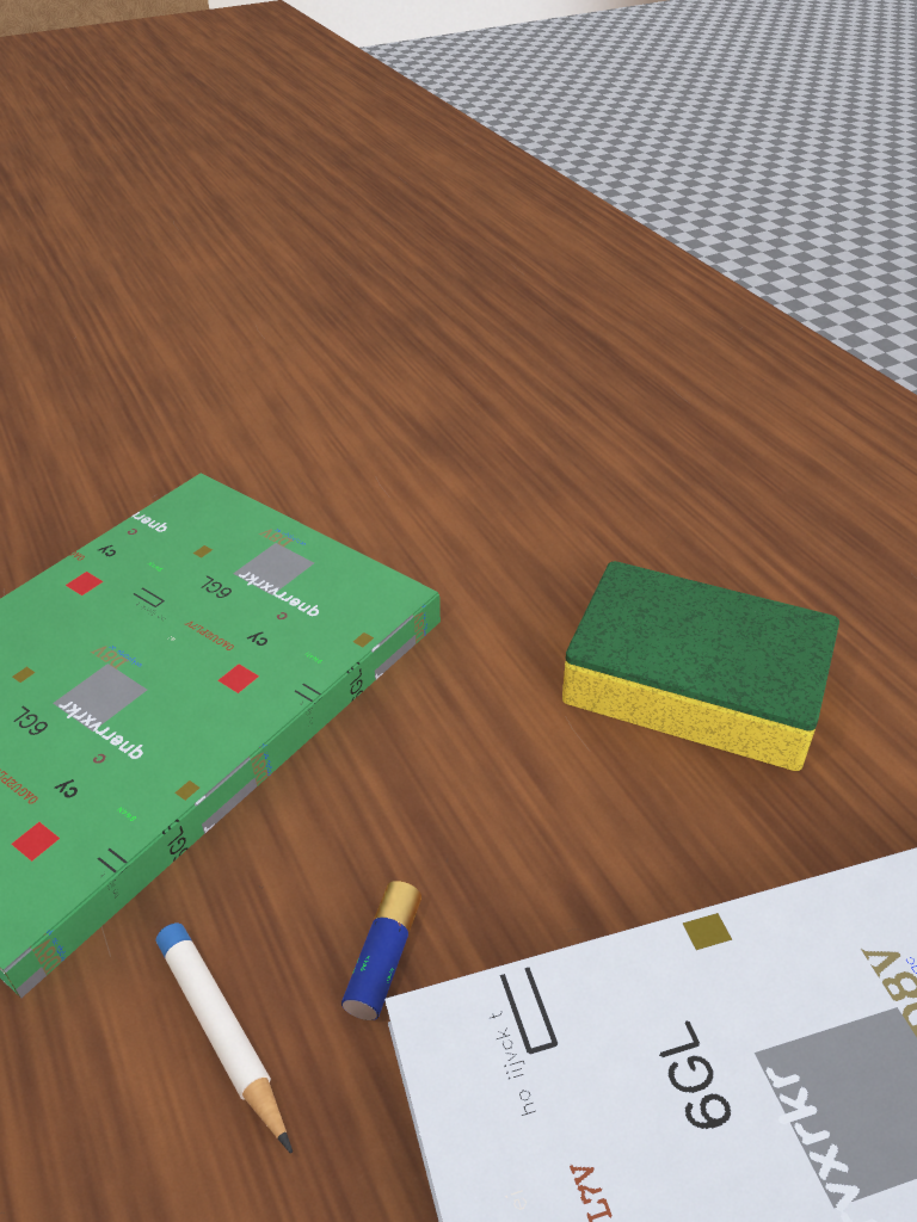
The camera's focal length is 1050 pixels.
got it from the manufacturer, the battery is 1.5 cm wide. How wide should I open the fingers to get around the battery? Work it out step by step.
True size = 1.5 cm (your figure)
No estimate is needed, so the answer is 1.5 cm.
